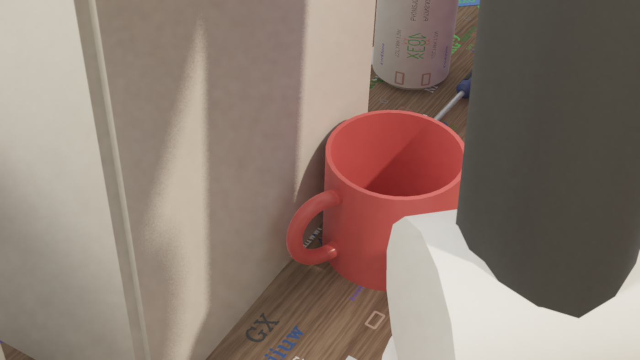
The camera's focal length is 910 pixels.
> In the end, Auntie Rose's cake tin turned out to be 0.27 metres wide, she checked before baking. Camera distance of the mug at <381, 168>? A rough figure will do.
0.63 metres
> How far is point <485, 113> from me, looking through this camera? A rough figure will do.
0.37 metres
